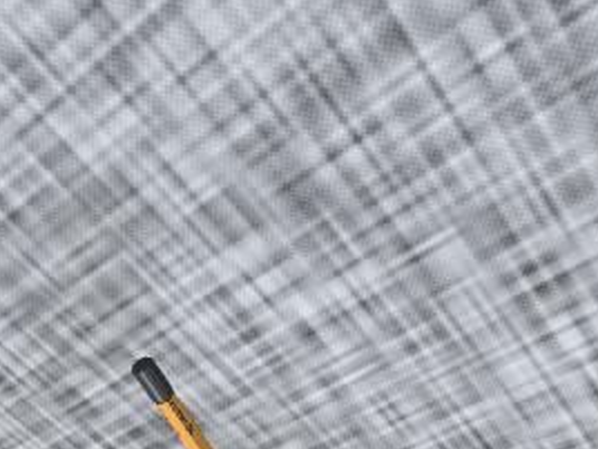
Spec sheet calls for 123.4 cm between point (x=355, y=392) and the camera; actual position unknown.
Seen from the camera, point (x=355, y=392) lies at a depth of 23.2 cm.
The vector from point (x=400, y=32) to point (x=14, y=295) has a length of 13.4 cm.
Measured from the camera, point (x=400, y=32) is 18.2 cm away.
